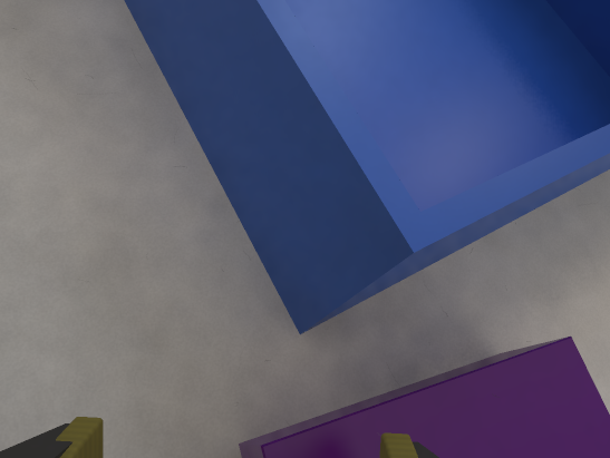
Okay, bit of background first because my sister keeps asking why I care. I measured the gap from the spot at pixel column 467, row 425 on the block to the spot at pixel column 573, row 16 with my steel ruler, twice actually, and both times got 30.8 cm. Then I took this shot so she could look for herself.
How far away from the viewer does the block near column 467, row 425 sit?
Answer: 15.6 cm
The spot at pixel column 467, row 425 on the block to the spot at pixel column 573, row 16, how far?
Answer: 30.8 cm
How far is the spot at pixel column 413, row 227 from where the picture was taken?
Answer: 11.3 cm
